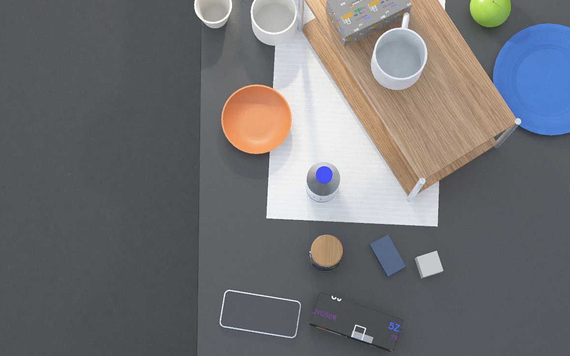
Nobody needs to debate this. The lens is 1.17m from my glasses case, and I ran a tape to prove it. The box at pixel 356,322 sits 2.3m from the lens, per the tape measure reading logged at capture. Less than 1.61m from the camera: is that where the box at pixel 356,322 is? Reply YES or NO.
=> NO
